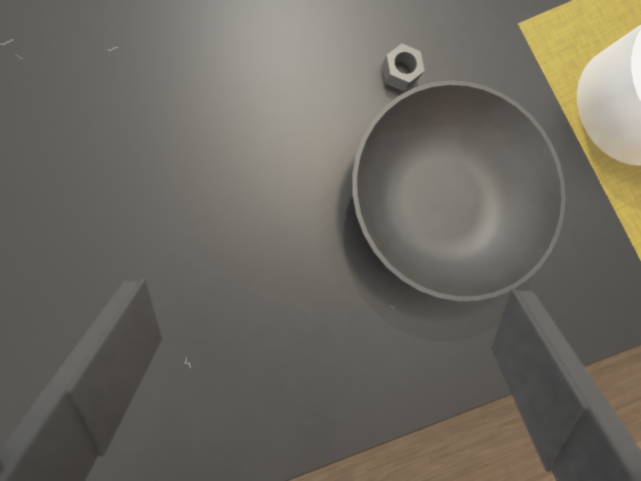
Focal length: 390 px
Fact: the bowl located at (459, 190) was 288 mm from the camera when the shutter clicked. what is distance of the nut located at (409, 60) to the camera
about 291 mm
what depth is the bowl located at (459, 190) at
288 mm
